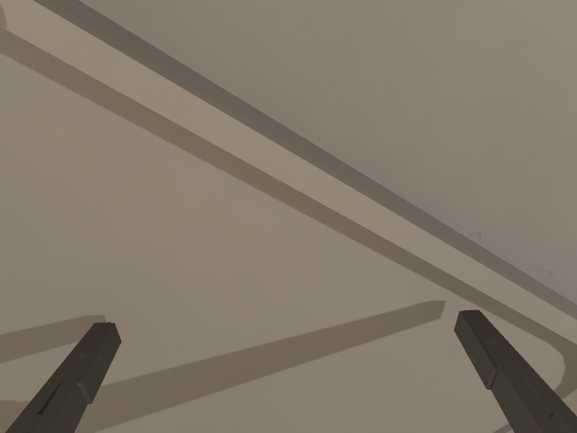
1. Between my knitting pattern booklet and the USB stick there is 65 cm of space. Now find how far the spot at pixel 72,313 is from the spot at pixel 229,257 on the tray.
About 5 cm
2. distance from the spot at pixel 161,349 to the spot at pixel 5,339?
About 4.5 cm
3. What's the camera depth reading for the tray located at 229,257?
About 9.4 cm
